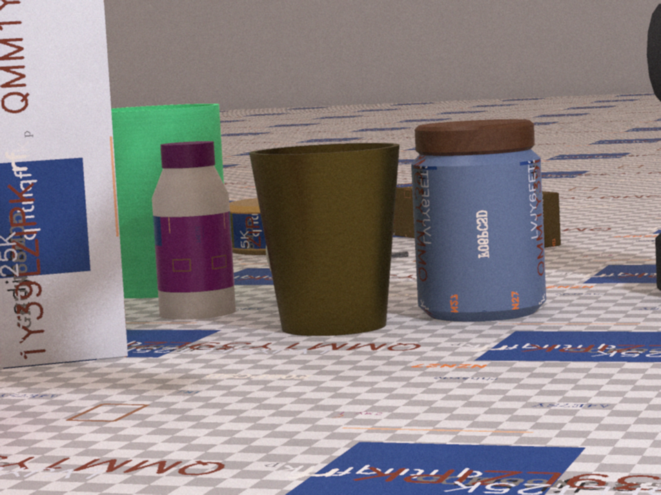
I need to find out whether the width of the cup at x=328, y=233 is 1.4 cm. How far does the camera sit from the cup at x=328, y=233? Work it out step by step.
Actual size ≈ 6.5 cm
Endpoints: (265, 242), (393, 236)
Size in the image = √((393 - 265)² + (242 - 236)²) = 128 px
Focal length ≈ 1810 px
Depth = focal length · actual size / size in the image = 1810 · 6.5 / 128 = 91.9 cm
